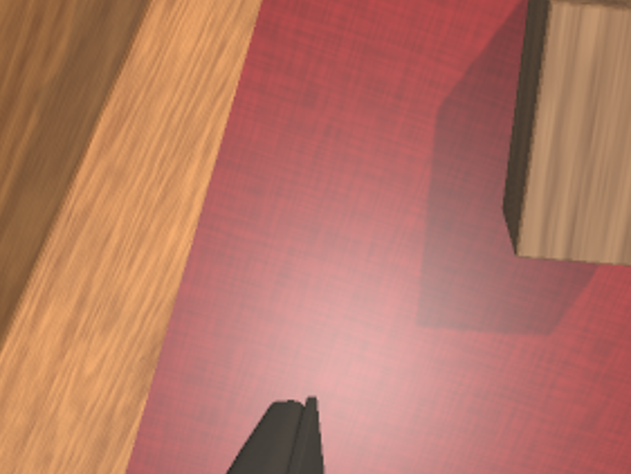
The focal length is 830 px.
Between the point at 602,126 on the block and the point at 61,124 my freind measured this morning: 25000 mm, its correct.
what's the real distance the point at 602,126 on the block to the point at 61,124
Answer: 25000 mm can't be right. It looks like about 1000 mm.
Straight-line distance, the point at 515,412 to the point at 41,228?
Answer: 969 mm.
